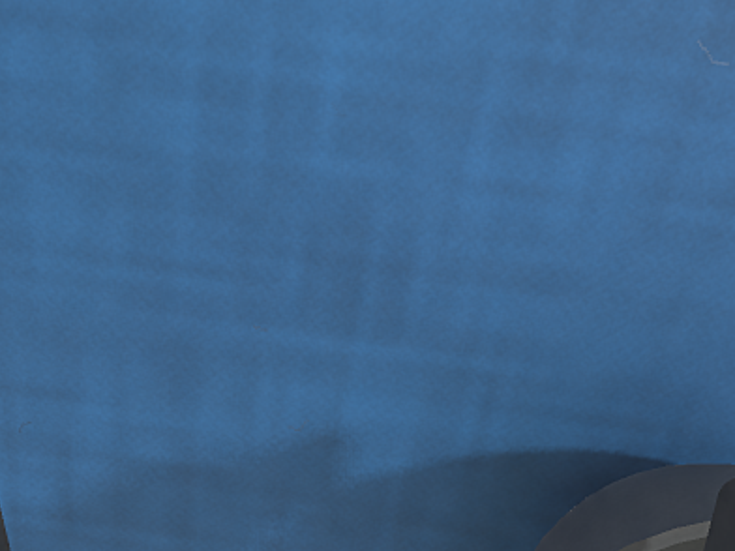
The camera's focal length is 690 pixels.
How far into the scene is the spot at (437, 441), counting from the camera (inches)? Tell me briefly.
That's 5.6 in.

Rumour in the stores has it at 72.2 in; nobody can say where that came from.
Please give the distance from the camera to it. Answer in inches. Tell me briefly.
The spot at (437, 441) sits about 5.6 in away.

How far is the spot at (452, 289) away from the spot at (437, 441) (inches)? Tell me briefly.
The distance is about 1.4 in.

